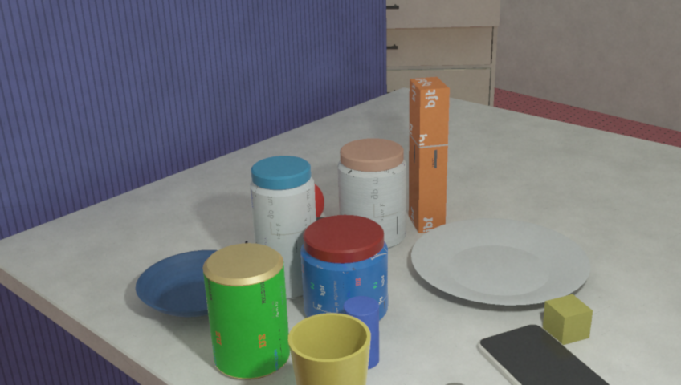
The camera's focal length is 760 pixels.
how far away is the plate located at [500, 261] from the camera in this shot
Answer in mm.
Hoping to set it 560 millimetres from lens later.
Approx. 889 millimetres
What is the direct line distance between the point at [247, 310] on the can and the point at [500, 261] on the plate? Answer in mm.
Approx. 345 millimetres
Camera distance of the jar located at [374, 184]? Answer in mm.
Approx. 887 millimetres
